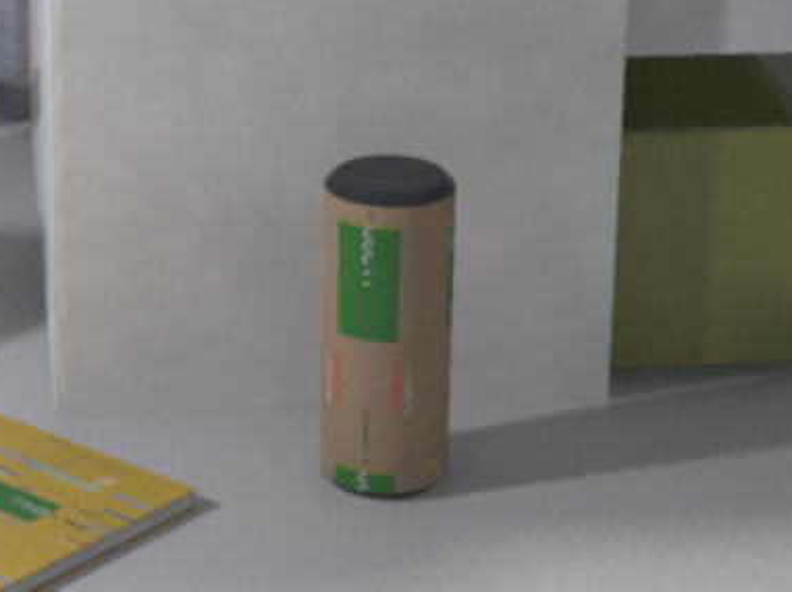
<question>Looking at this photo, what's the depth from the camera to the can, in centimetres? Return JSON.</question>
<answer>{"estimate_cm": 116.3}</answer>
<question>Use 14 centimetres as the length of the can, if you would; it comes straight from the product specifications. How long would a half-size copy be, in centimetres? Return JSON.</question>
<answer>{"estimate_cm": 7}</answer>
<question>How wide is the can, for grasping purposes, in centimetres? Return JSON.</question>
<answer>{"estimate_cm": 5.1}</answer>
